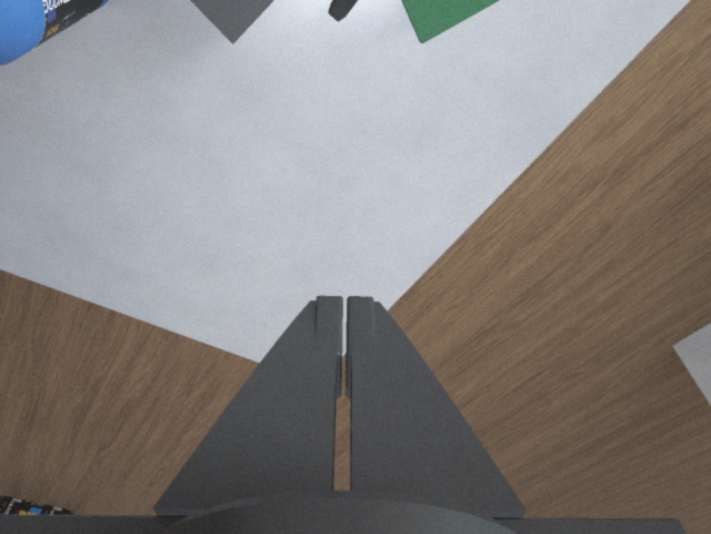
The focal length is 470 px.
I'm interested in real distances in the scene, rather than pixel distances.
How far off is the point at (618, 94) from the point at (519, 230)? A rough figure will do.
16 inches
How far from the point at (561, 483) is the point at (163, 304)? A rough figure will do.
92 inches
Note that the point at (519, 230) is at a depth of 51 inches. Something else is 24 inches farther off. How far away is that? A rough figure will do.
75 inches
